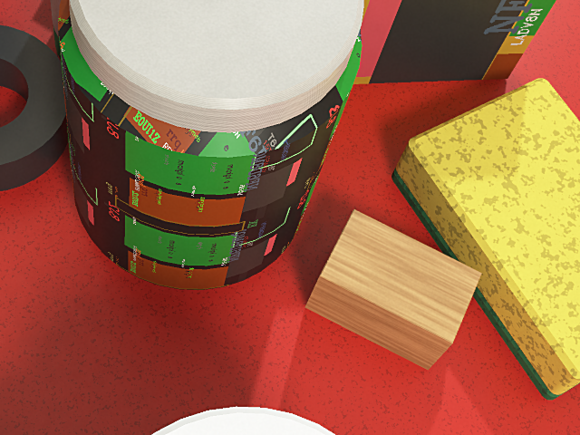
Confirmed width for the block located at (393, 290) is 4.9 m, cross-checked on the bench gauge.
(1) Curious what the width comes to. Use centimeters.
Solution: Roughly 4.9 centimeters. The 4.9 m figure must have the wrong number or unit.
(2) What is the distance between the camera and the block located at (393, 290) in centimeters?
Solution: 32.6 centimeters.
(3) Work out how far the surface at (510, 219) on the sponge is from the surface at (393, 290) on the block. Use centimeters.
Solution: 5.4 centimeters.
